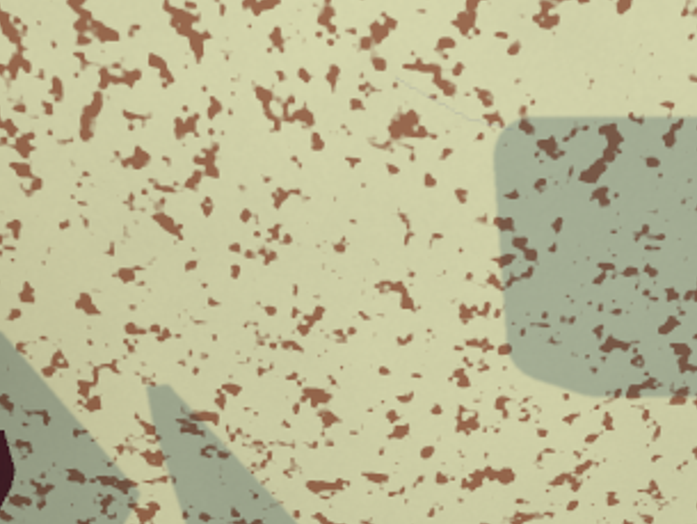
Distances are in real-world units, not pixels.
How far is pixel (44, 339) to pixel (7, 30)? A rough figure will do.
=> 4 cm
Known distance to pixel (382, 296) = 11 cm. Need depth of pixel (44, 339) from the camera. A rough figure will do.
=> 12 cm
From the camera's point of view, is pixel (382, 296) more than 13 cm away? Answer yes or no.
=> no
